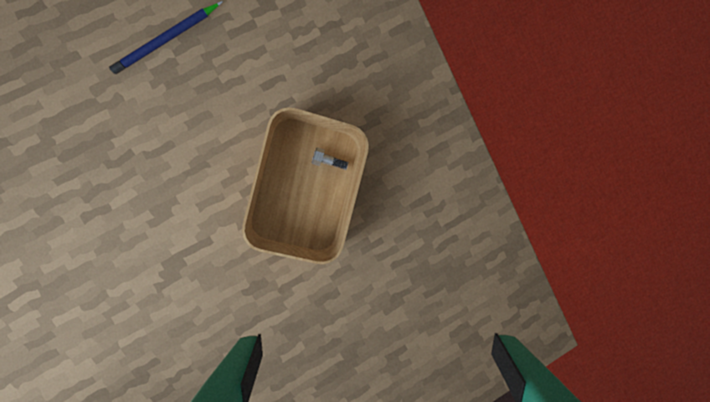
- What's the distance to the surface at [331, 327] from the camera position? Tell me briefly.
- Looks like 392 mm.
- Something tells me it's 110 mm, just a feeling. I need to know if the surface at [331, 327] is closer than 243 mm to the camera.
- no
